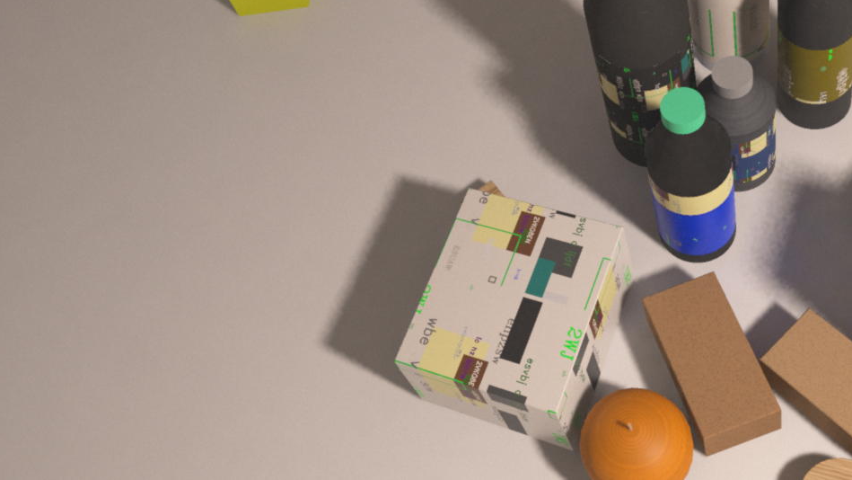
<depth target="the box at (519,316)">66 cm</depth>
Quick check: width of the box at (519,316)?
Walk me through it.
Distance from the camera = 66.0 cm, as given
Endpoints: (428, 280), (610, 344)
Size in the image = √((610 − 428)² + (344 − 280)²) = 193 px
Focal length ≈ 1170 px
Actual size = distance from the camera × size in the image ÷ focal length = 66.0 × 193 ÷ 1170 = 10.9 cm
